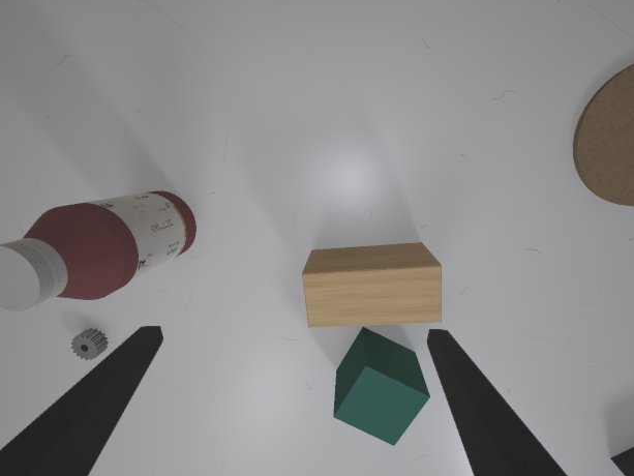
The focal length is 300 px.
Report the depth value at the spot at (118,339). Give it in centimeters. about 27.2 centimetres
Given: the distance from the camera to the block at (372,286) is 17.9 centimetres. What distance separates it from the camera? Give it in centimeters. 17.9 centimetres
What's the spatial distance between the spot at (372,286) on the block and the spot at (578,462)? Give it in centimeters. about 26.2 centimetres
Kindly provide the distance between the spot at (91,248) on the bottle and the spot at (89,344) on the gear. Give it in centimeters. about 16.3 centimetres
